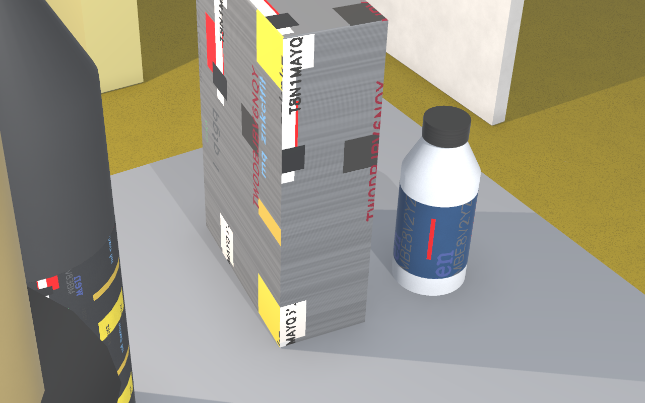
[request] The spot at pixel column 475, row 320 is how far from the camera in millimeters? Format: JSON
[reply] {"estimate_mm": 663}
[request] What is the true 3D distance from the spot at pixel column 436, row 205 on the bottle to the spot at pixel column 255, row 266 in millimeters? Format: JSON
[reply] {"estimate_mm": 122}
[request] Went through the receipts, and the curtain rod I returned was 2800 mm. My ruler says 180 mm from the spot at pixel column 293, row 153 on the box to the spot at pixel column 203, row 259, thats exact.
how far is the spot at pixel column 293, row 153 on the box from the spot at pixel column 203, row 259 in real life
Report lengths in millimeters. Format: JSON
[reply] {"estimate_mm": 180}
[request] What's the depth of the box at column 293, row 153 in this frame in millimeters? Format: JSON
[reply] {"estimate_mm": 552}
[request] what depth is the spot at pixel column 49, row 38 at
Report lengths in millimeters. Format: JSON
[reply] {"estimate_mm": 411}
